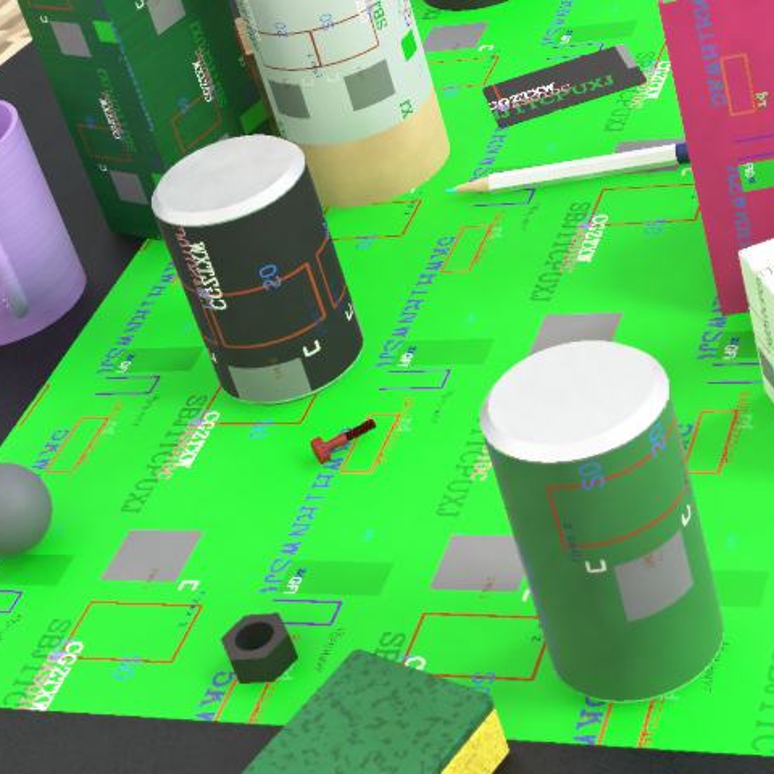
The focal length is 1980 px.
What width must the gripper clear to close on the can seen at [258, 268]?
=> Around 7.2 centimeters
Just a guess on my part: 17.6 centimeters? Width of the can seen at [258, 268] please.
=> Around 7.2 centimeters
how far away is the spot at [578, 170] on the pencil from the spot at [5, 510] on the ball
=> Around 35.3 centimeters
